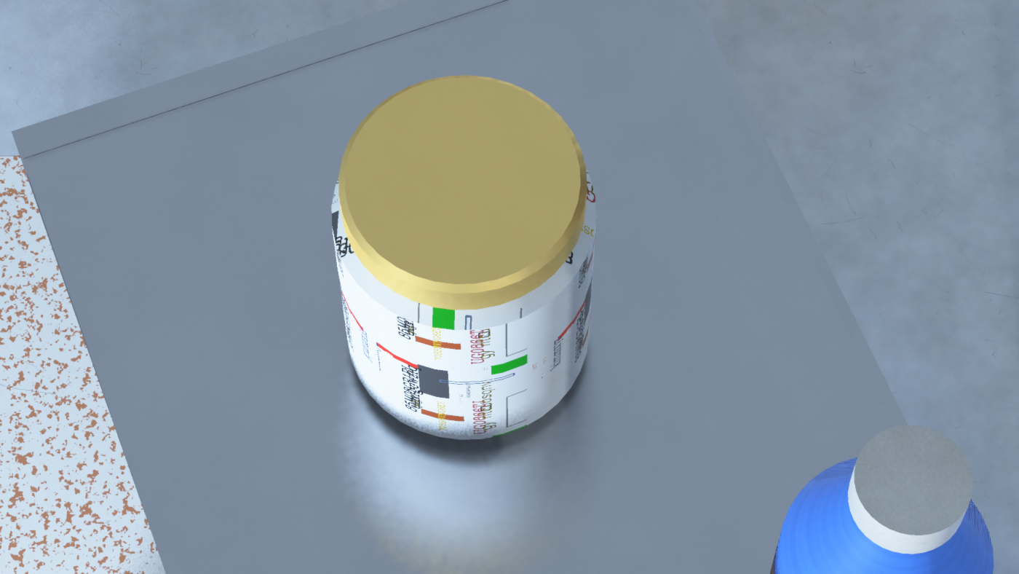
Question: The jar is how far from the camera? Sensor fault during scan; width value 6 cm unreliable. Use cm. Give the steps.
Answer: True size ≈ 7.7 cm
Opposite edges: (336, 257), (593, 257)
Size in pixels = 593 - 336 = 257 px
Focal length ≈ 2570 px
Distance from the camera = focal length × true size / size in pixels = 2570 × 7.7 / 257 = 77.0 cm
